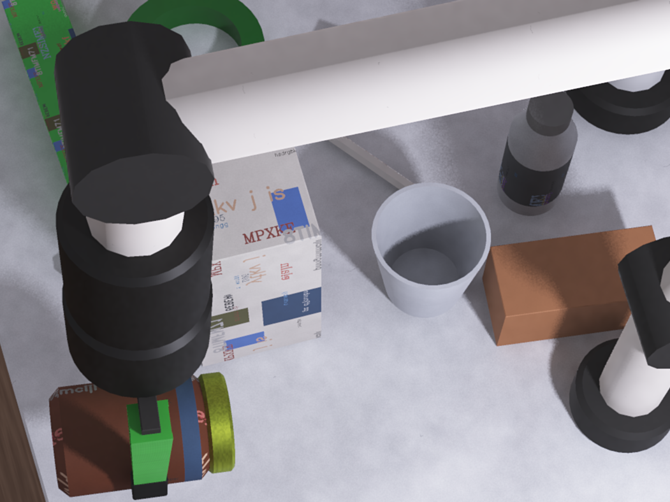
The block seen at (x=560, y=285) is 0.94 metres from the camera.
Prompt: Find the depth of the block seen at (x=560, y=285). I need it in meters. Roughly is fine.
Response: The block seen at (x=560, y=285) sits 0.94 metres from the camera.

